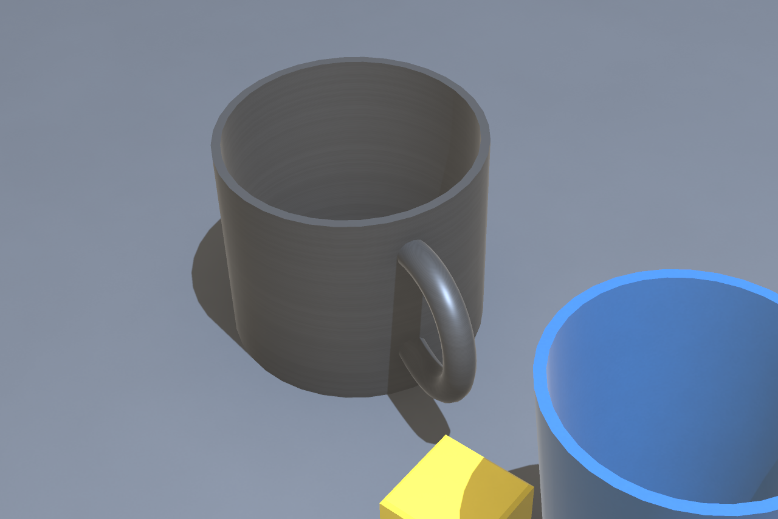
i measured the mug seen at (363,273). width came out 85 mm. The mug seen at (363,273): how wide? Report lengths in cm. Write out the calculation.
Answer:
Actual span ≈ 8.5 cm (your figure)
Answer: 8.5 cm
